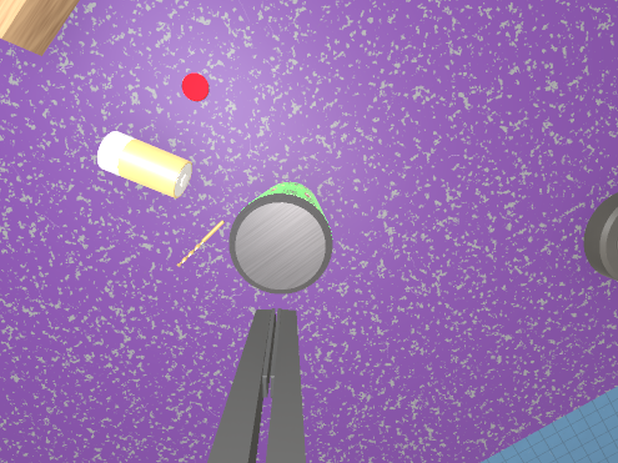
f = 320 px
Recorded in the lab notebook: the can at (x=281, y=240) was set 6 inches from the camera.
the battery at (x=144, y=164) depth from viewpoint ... 9 inches
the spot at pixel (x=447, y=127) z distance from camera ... 11 inches
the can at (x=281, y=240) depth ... 6 inches
